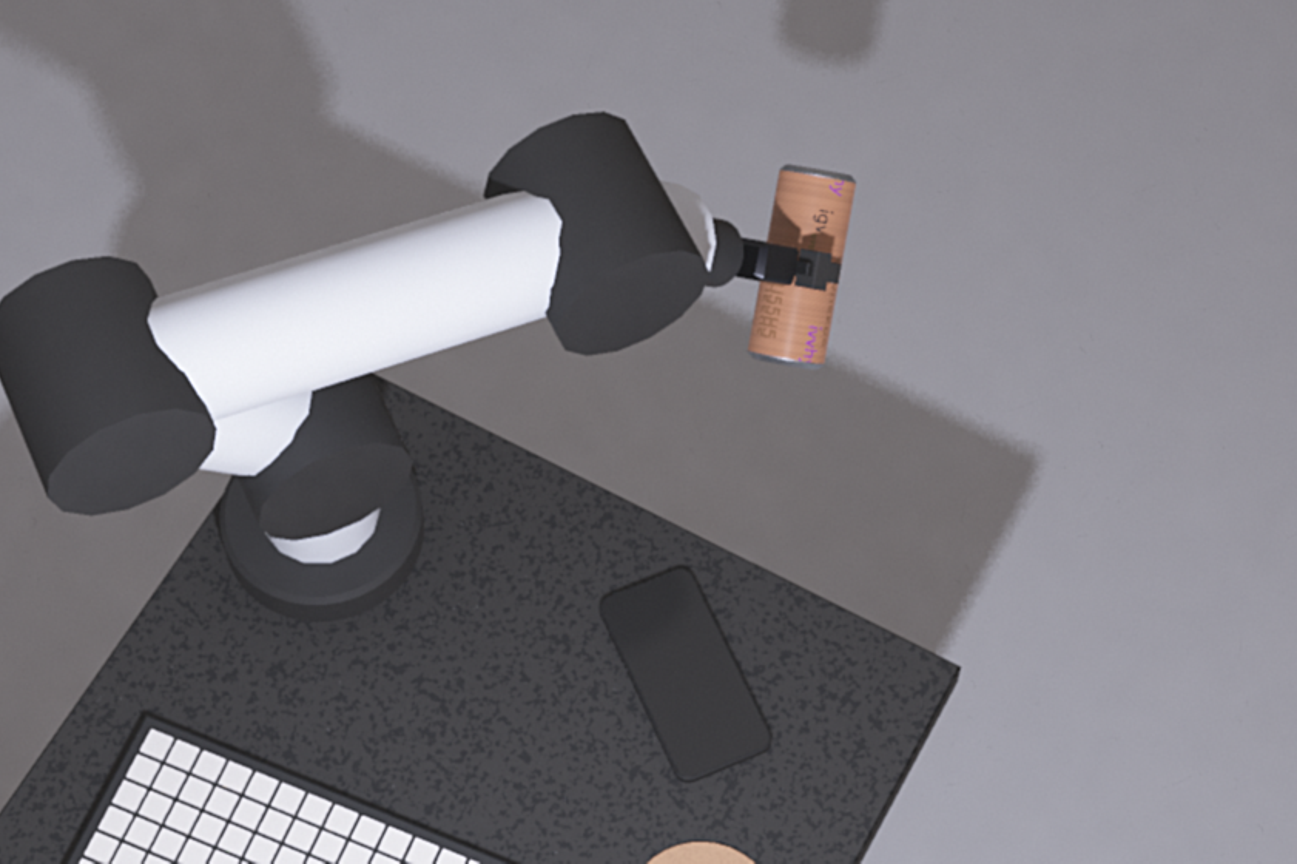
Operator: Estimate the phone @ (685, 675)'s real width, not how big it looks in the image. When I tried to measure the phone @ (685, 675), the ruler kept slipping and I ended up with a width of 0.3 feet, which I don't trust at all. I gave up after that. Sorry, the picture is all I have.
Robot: Roughly 0.2 feet
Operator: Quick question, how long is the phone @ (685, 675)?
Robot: Roughly 0.5 feet
